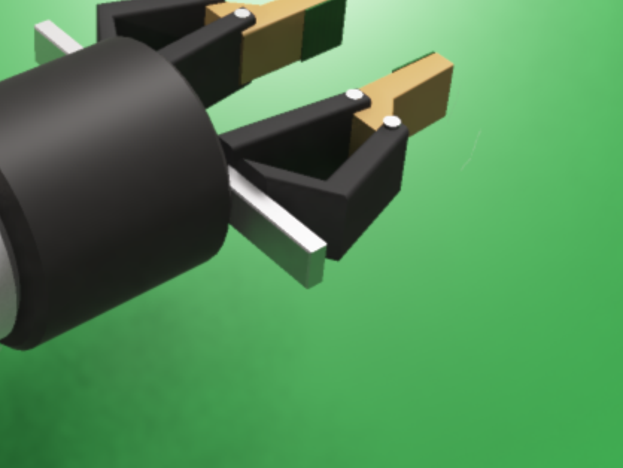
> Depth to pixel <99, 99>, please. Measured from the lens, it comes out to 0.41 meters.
0.41 meters
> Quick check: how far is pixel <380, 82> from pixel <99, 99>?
approximately 0.09 meters
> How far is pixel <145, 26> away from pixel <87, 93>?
approximately 0.076 meters
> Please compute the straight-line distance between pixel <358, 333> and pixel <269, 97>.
approximately 0.091 meters
